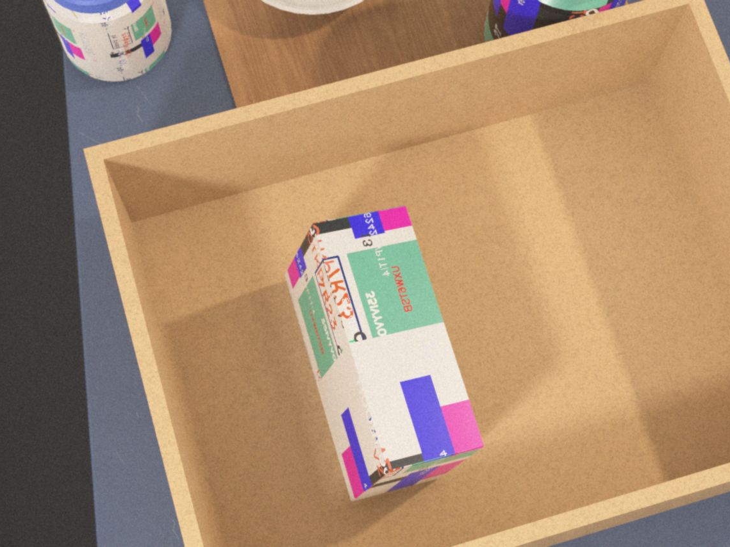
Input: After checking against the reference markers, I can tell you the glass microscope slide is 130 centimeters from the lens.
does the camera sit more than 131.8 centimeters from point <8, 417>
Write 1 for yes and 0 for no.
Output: 1
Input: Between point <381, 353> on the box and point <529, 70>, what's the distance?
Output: Approximately 22 centimeters
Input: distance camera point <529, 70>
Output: Approximately 86.6 centimeters
